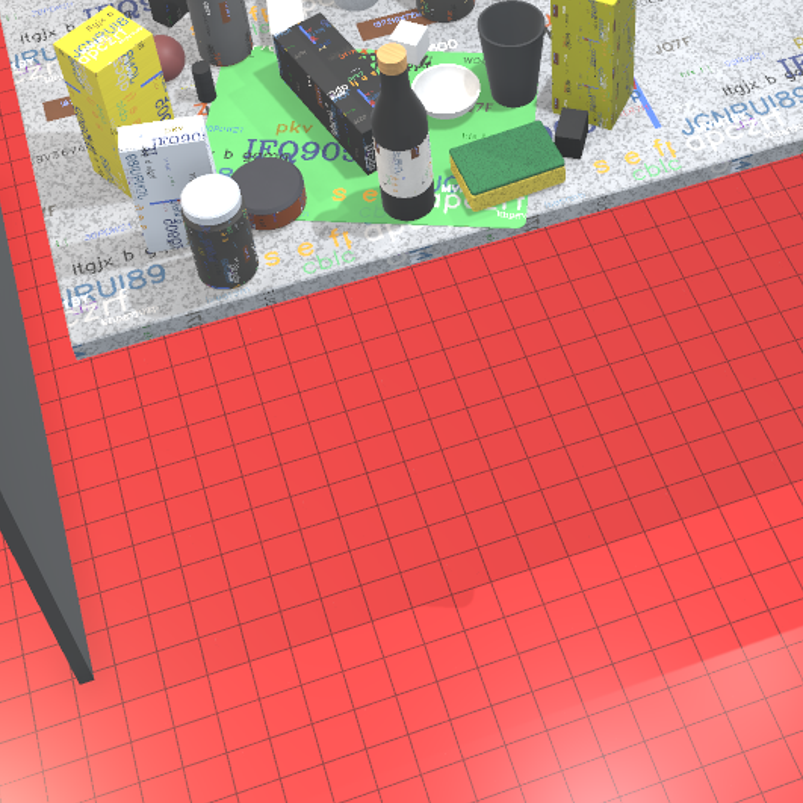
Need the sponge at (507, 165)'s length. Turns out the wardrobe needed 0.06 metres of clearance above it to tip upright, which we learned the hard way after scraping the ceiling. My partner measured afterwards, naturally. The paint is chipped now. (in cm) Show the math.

Distance from the camera: about 190.2 cm
Endpoints: (457, 182), (557, 148)
Span in pixels = sqrt((557 - 457)^2 + (182 - 148)^2) = 106 px
Focal length: about 1700 px
Actual span = distance from the camera * span in pixels / focal length = 190.2 * 106 / 1700 = 11.9 cm
